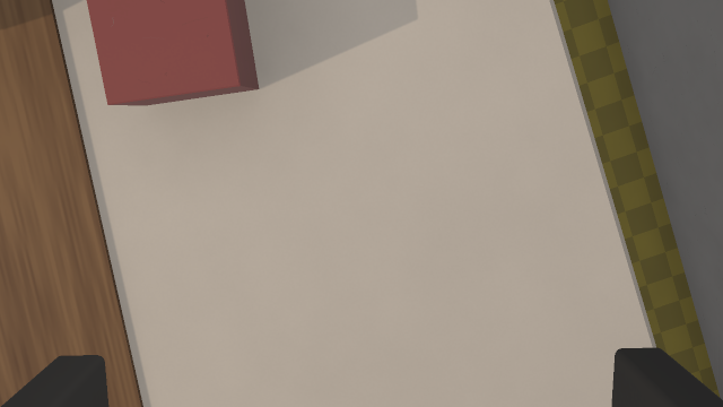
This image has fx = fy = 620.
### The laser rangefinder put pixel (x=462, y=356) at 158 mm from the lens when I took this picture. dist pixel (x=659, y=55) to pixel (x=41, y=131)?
498 mm

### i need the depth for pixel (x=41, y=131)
148 mm

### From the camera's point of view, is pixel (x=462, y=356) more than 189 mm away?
No

